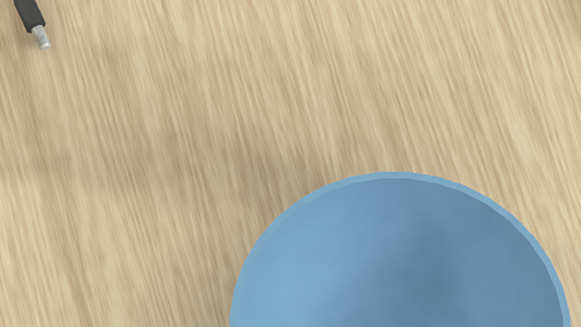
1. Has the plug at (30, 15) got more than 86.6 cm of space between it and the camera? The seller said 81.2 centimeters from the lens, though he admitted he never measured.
Yes.
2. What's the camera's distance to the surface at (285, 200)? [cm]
105.3 cm.
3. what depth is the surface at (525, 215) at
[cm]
105.6 cm.
